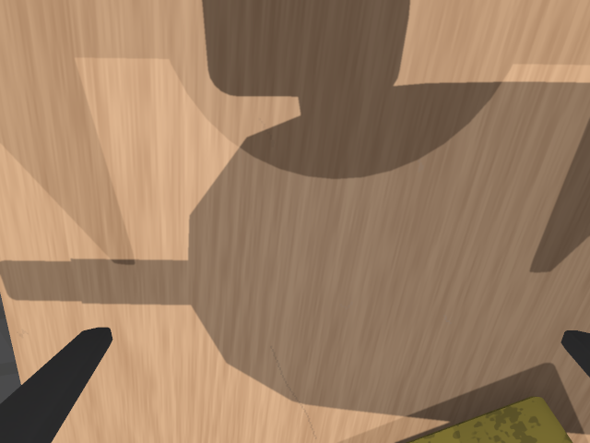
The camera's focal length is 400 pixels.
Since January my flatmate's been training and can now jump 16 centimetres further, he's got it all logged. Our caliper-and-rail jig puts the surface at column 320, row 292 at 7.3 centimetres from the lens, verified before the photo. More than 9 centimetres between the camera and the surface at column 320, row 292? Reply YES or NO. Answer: NO
